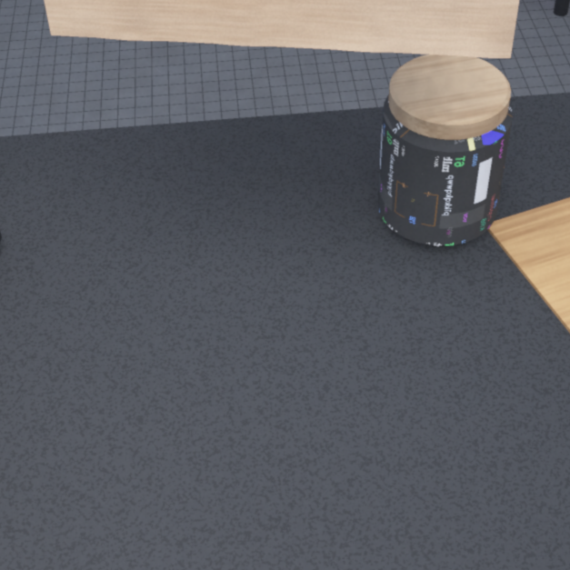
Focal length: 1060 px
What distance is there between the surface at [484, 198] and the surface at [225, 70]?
My estimate is 1.357 m.
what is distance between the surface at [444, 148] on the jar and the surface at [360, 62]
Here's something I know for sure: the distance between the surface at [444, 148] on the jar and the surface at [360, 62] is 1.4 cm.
1.4 cm can't be right. It looks like about 1.377 m.
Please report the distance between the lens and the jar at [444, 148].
0.647 m or so.
